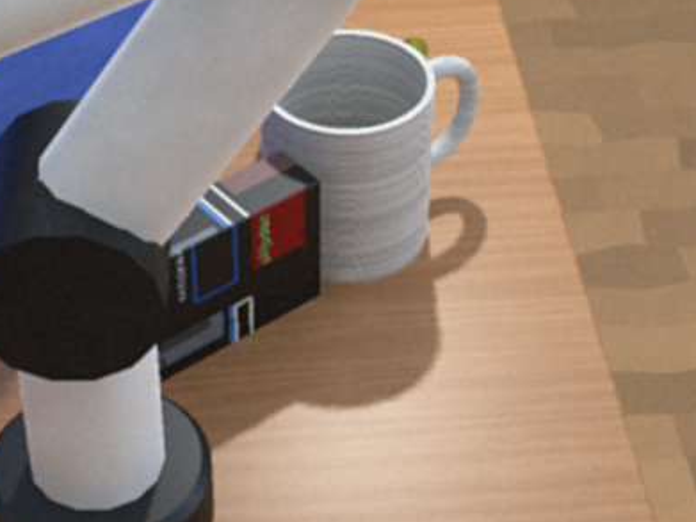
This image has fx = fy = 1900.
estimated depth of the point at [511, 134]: 37 inches.
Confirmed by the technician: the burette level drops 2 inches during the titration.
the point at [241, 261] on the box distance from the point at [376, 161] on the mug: 3 inches.
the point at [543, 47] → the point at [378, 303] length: 53 inches.
